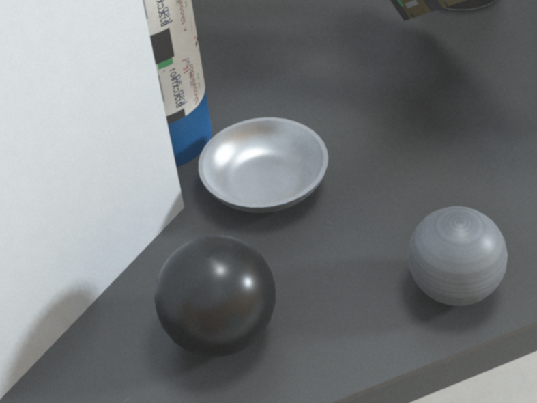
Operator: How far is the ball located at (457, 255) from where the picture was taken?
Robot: ~50 centimetres
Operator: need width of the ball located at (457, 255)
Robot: ~6 centimetres
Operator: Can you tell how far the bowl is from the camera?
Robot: ~63 centimetres
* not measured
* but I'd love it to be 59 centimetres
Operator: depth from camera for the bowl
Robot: ~63 centimetres
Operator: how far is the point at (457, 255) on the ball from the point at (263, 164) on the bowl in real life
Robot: ~18 centimetres
